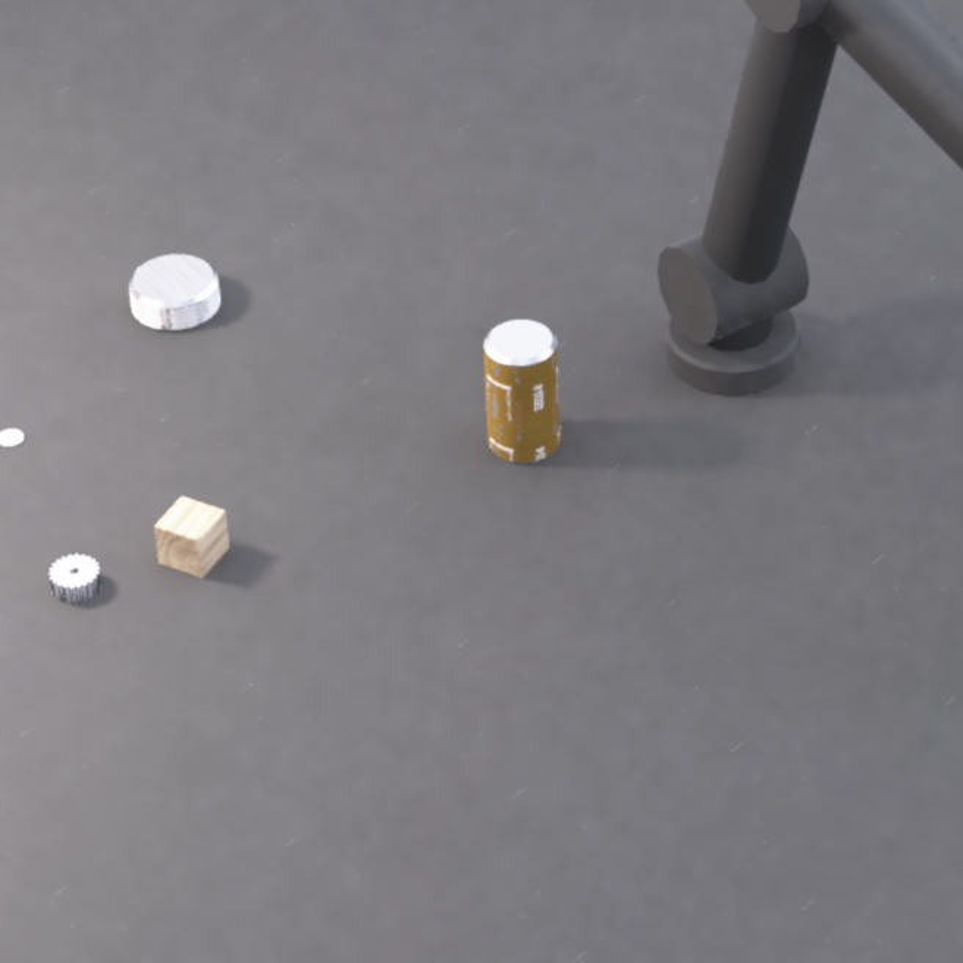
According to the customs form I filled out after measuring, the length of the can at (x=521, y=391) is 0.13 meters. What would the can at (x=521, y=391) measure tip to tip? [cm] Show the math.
Physical size = 13.0 cm (as stated)
So the length is 13.0 cm.
